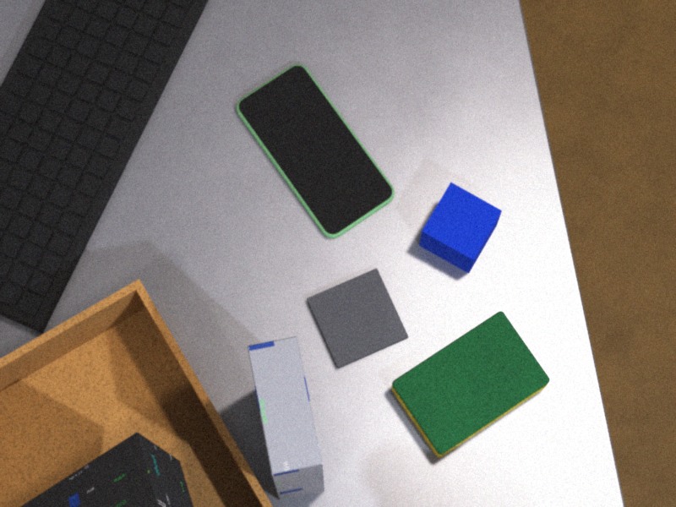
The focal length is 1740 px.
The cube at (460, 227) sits 146 cm from the camera.
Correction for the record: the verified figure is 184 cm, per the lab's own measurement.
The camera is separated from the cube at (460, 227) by 184 cm.
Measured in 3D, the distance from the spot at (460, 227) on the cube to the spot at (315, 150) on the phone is 19 cm.
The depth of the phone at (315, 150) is 192 cm.
